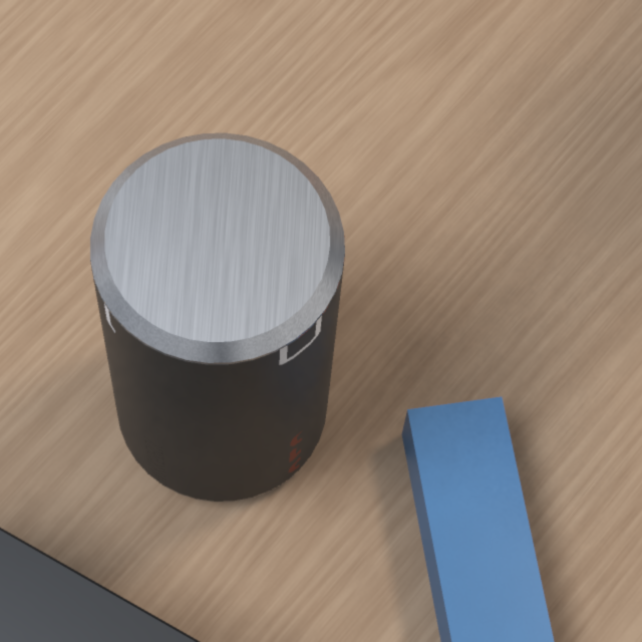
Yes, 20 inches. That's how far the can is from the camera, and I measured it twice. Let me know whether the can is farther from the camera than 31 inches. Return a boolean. false
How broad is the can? ~3 inches
